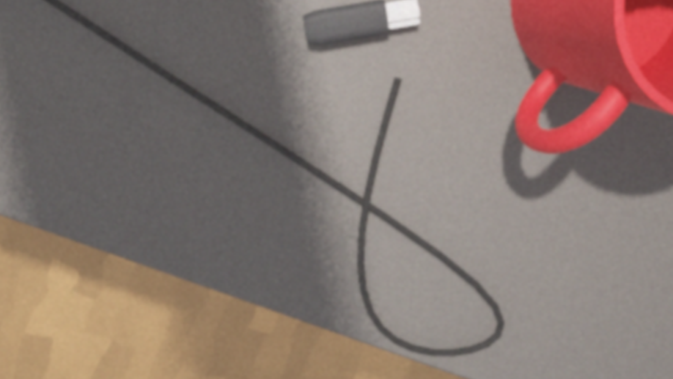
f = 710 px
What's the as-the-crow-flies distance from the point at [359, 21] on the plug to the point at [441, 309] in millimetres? The point at [359, 21] on the plug and the point at [441, 309] are 160mm apart.
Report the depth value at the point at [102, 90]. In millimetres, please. The camera is separated from the point at [102, 90] by 345mm.
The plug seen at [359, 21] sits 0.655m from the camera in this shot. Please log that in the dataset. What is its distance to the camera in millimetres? Measured from the camera, the plug seen at [359, 21] is 655mm away.
